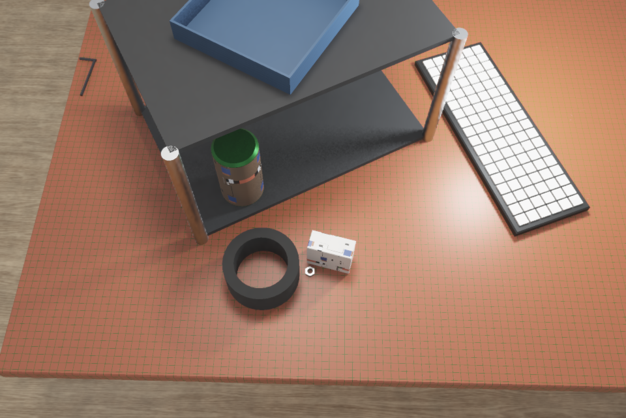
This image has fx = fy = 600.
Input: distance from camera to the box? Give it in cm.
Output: 83.1
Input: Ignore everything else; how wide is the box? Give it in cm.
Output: 6.4
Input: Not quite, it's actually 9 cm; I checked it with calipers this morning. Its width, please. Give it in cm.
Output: 9
